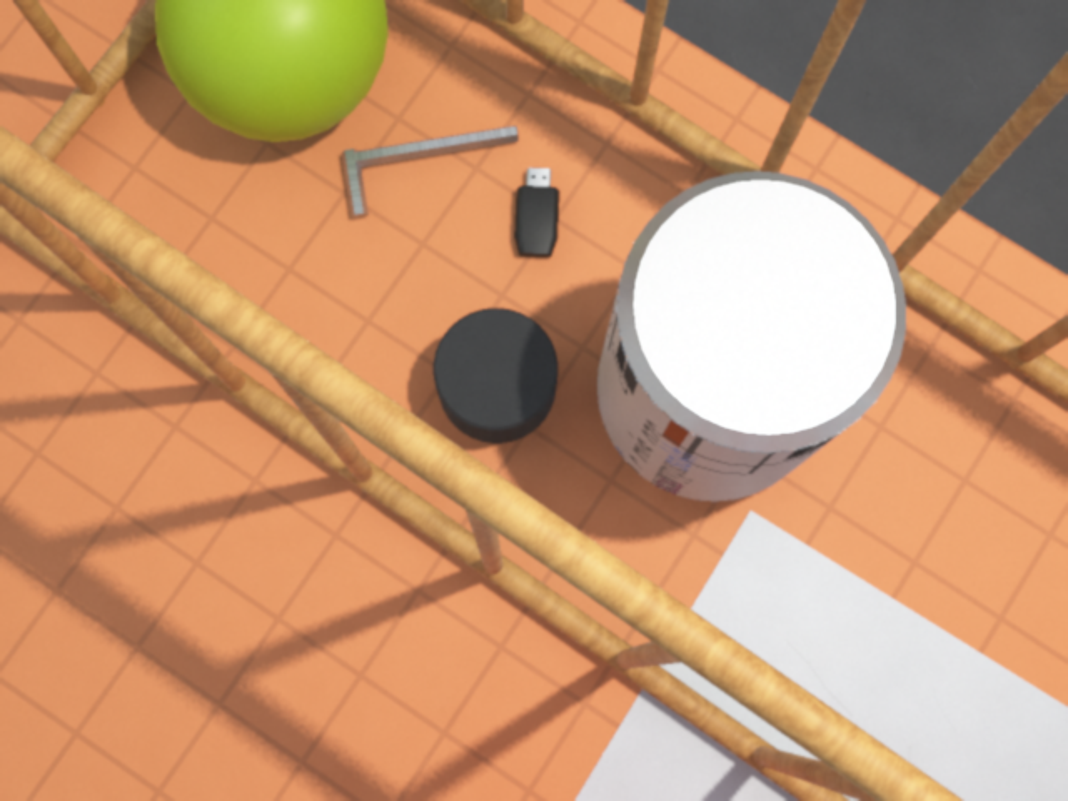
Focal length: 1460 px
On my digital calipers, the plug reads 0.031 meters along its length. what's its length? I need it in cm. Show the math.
True span ≈ 3.1 cm (as stated)
So the length is 3.1 cm.
